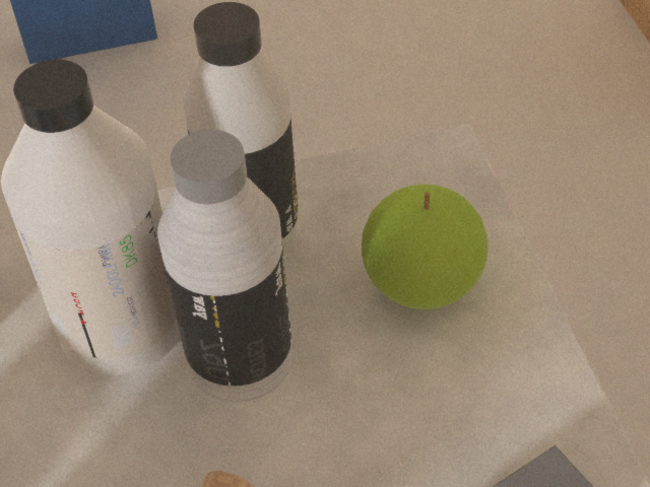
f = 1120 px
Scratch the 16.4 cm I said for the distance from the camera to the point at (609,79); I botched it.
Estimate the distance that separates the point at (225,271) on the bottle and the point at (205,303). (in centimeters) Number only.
2.5
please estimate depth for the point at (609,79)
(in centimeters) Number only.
185.1
